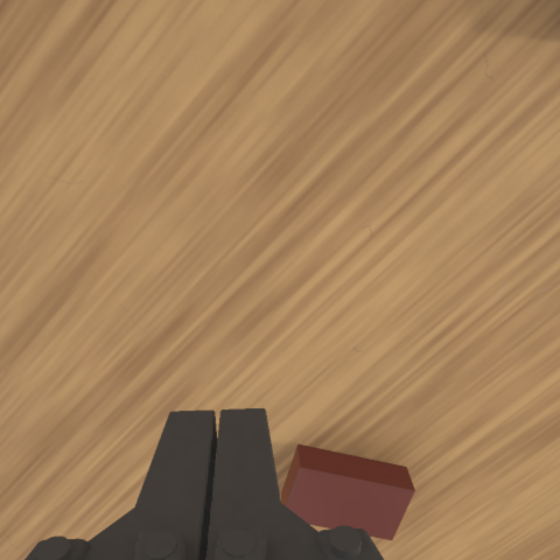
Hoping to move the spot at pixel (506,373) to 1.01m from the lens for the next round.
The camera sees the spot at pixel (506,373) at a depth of 0.25m.
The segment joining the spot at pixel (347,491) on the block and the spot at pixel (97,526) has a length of 0.14m.
